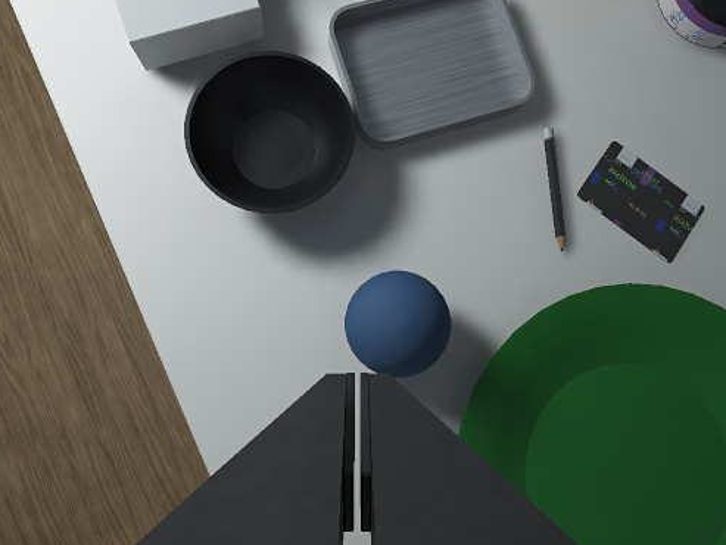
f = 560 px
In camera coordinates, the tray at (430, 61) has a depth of 41 centimeters.
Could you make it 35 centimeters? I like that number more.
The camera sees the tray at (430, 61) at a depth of 41 centimeters.
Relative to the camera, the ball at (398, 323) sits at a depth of 32 centimeters.
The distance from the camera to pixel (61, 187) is 103 centimeters.
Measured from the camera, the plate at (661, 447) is 39 centimeters away.
